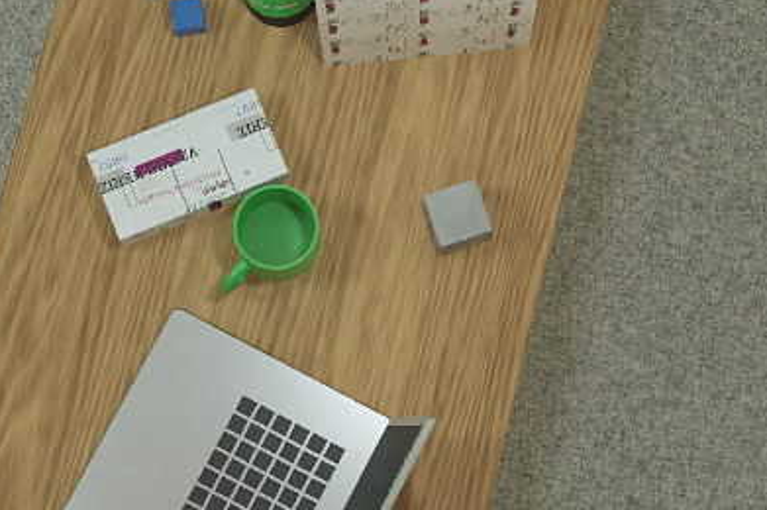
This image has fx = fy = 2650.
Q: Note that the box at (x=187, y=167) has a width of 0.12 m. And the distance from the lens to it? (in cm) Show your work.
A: Actual size = 12.0 cm, as given
Opposite edges: (170, 122), (206, 212)
Apparent size = sqrt((206 - 170)**2 + (212 - 122)**2) = 97 px
Distance = focal length * actual size / apparent size = 2650 * 12.0 / 97 = 327.8 cm
